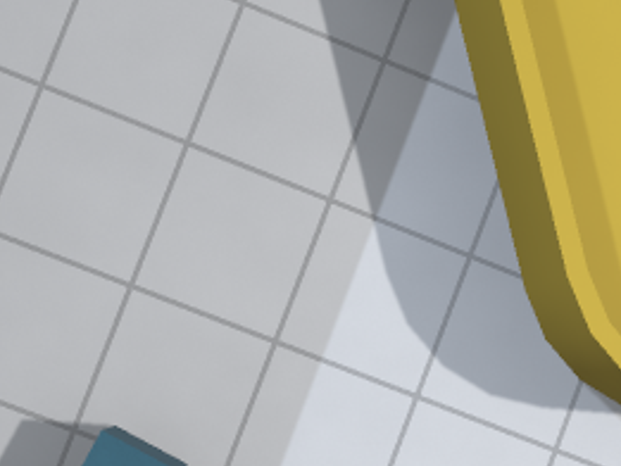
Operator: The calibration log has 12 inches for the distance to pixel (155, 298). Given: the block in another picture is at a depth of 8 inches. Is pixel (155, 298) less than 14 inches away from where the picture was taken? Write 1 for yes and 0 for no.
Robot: 1
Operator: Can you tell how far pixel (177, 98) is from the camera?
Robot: ~13 inches
